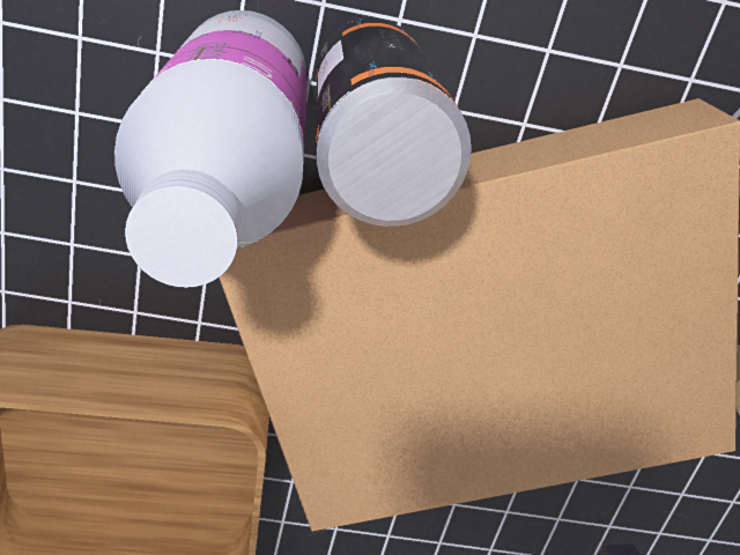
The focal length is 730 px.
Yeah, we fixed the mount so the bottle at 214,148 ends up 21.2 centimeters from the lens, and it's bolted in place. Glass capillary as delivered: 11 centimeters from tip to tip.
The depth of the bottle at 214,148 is 21.2 centimeters.
